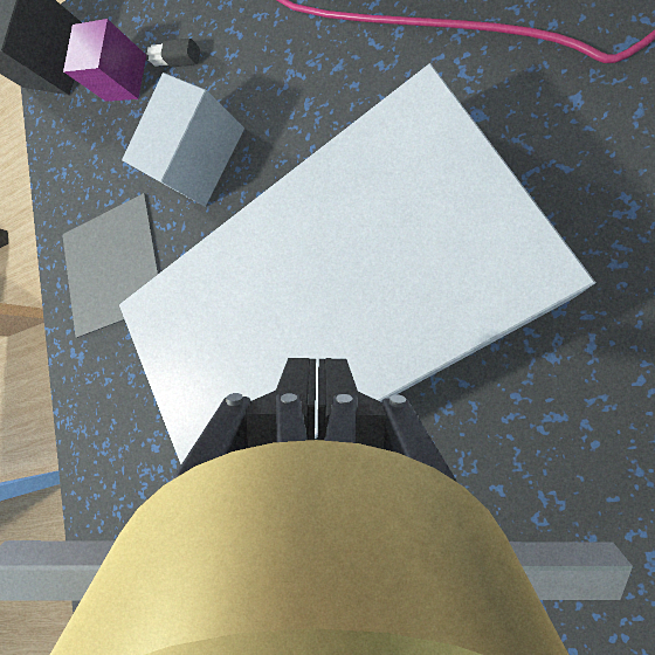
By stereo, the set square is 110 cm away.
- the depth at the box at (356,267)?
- About 19.7 cm
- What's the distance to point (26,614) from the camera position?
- About 148.7 cm
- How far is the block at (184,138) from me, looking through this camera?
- About 24.4 cm
